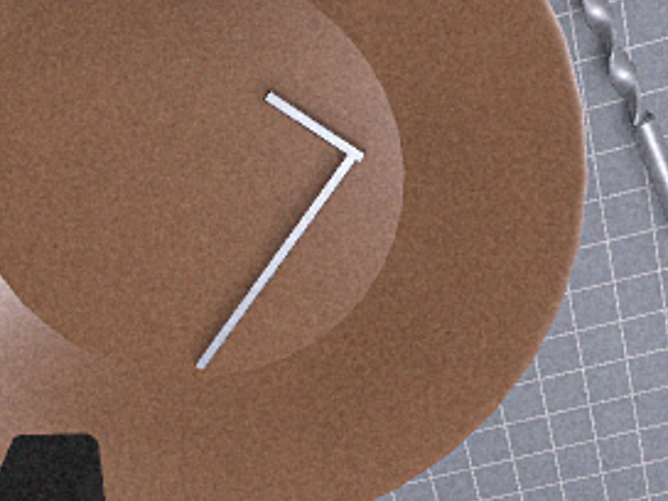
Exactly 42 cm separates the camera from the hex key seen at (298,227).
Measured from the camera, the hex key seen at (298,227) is 42 cm away.
